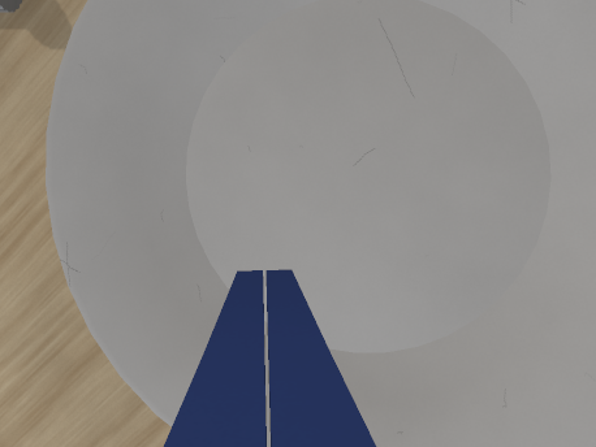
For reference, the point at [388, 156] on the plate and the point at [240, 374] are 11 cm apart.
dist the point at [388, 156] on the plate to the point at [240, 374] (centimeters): 11
